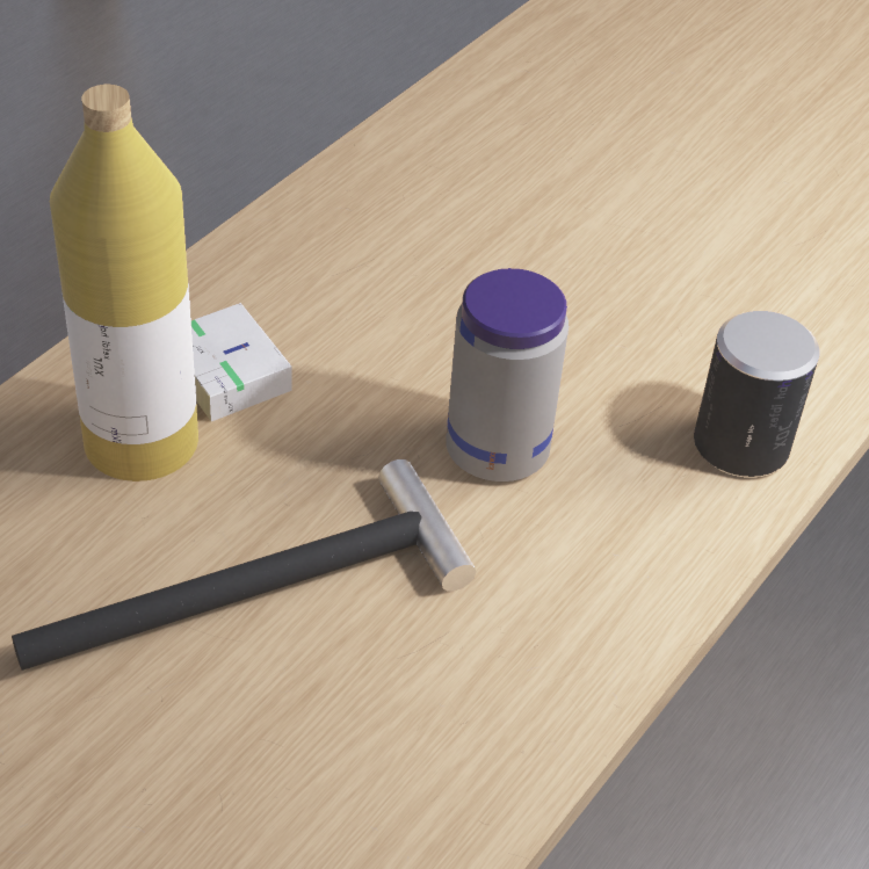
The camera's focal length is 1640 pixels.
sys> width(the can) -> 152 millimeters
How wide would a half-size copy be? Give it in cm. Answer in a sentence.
That comes to 7.6 centimeters.
